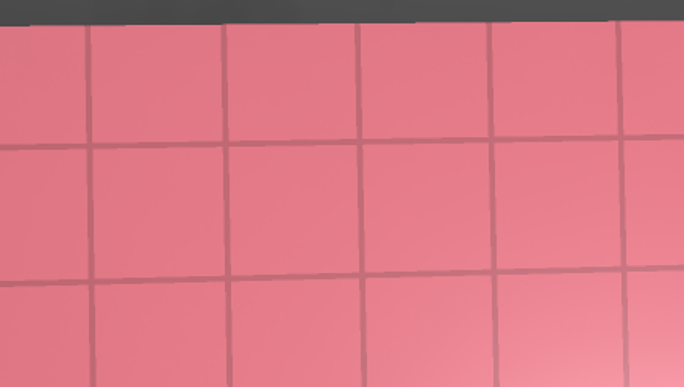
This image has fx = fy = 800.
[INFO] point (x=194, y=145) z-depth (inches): 5.9
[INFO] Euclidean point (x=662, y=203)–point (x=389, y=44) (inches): 2.4
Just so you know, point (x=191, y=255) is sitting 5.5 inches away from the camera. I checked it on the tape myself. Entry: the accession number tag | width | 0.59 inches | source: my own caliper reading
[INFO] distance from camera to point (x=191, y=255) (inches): 5.5
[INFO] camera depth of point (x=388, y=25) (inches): 5.6
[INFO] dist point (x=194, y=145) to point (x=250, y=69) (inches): 0.7
